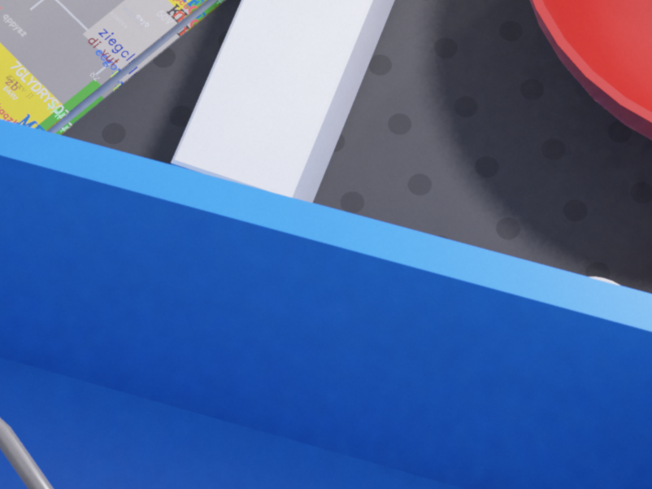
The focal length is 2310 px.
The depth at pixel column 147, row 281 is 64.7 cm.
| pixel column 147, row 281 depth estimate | 64.7 cm |
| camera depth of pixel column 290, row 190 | 73.2 cm |
